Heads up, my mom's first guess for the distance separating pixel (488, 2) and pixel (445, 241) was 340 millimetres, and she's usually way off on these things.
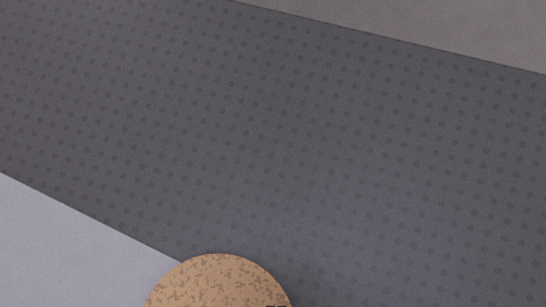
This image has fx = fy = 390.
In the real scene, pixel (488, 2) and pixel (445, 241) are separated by 504 millimetres, point to point.
